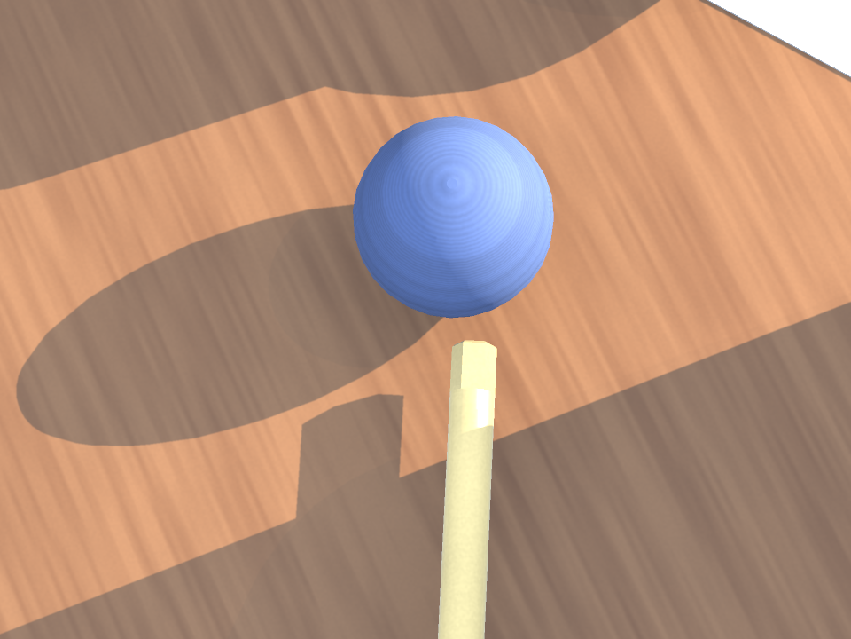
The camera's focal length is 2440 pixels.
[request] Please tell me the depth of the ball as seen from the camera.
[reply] Maybe 46.5 centimeters.
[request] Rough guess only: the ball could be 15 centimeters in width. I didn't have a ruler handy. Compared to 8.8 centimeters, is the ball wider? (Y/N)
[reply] N
